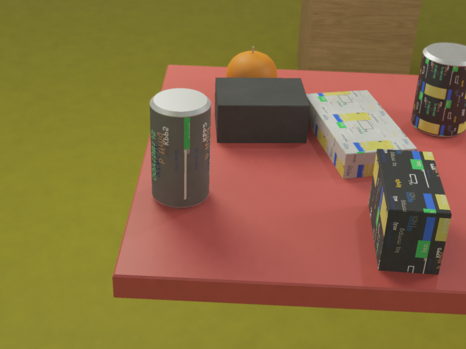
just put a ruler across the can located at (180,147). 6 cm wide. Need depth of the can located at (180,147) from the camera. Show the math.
Actual span ≈ 6.0 cm (as stated)
Edge pixels: (151, 148), (209, 148)
Span in pixels = 209 - 151 = 58 px
Focal length ≈ 760 px
Distance from the camera = focal length * actual span / span in pixels = 760 * 6.0 / 58 = 78.6 cm
